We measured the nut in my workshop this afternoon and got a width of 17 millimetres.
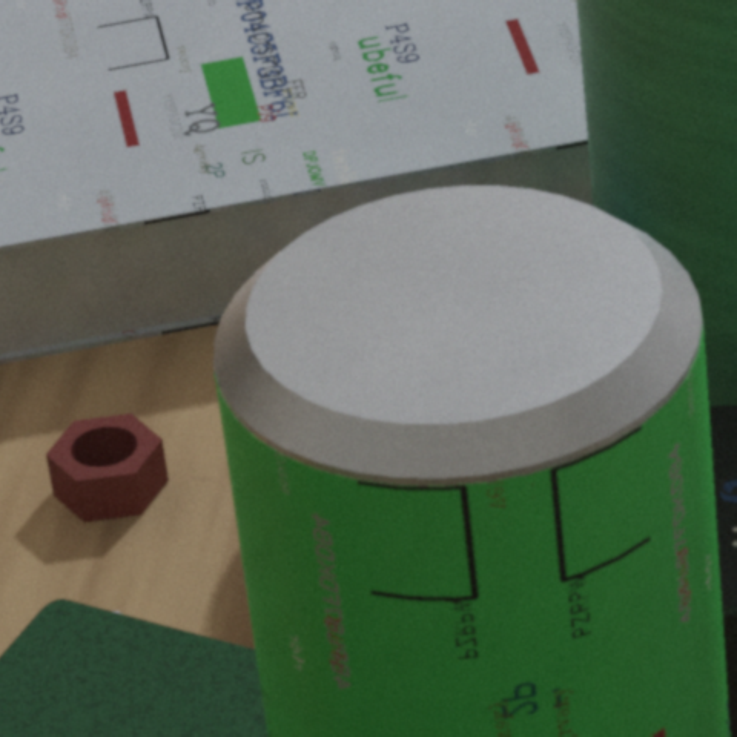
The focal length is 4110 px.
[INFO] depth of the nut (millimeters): 604
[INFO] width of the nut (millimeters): 17
